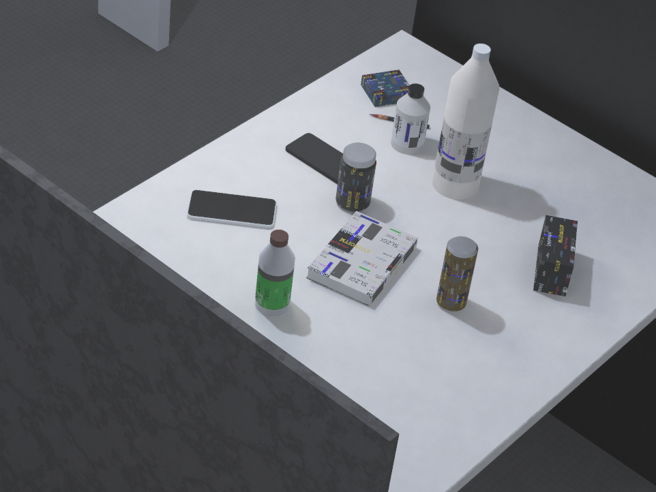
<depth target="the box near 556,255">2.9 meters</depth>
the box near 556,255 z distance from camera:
2.9 meters
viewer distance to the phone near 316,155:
3.1 meters
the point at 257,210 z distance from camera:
3 meters
